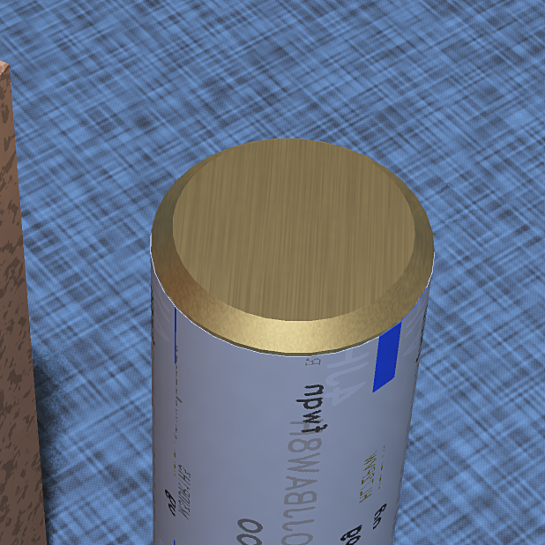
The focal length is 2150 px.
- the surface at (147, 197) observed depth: 581 mm
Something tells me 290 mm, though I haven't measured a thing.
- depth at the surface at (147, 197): 581 mm
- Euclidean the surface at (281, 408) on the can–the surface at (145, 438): 138 mm
